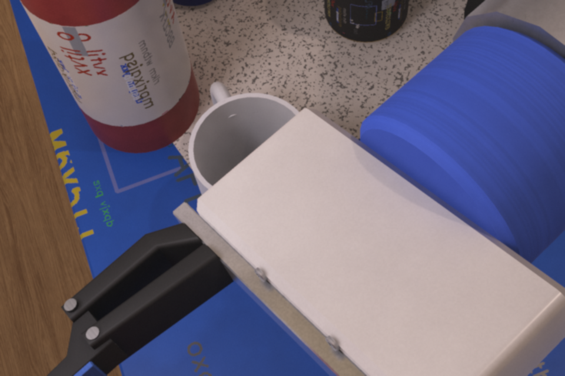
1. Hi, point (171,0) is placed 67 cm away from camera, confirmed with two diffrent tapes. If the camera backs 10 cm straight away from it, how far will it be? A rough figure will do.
That would be 77 cm.
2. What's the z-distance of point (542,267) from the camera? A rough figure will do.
It's 70 cm away.
